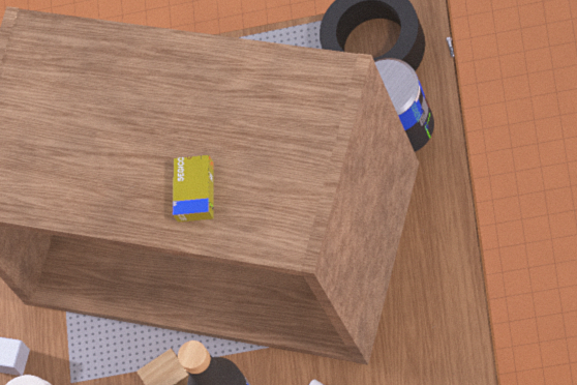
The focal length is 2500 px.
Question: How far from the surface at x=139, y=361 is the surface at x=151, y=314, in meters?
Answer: 0.06 m

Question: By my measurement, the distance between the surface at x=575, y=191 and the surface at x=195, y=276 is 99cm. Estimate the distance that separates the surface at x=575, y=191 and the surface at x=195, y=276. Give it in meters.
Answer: 0.99 m

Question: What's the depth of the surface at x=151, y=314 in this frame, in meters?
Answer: 2.94 m

